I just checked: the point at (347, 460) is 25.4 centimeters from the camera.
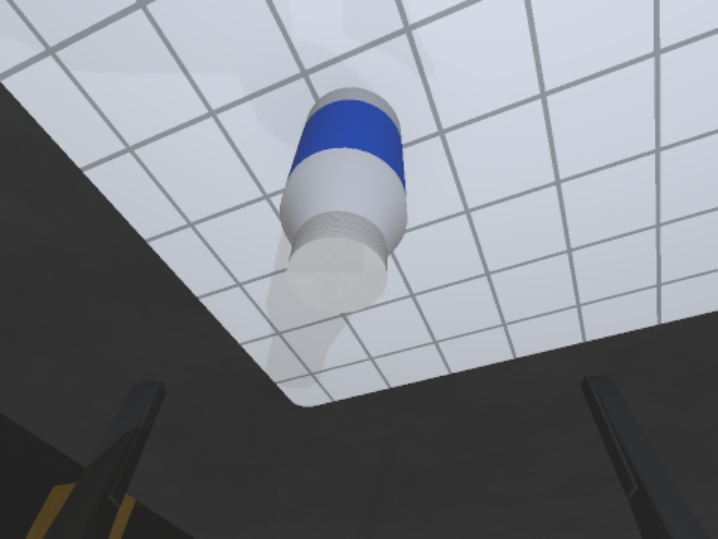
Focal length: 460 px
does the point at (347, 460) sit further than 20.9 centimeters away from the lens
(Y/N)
Y

